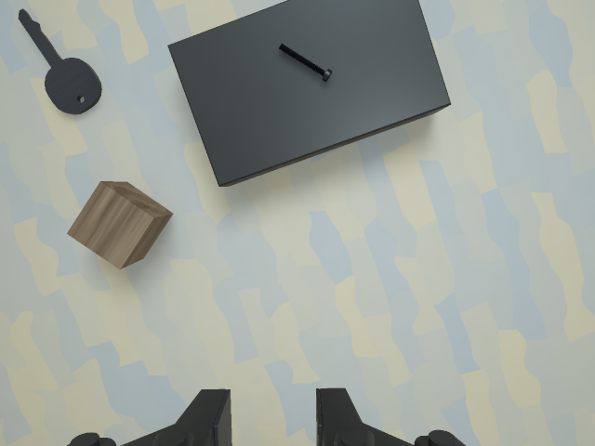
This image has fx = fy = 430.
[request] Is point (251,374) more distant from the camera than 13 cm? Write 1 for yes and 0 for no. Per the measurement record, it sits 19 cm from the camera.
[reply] 1
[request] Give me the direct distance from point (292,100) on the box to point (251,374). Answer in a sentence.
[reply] I get 12 cm.
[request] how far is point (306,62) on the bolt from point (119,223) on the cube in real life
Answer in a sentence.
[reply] It comes to 9 cm.
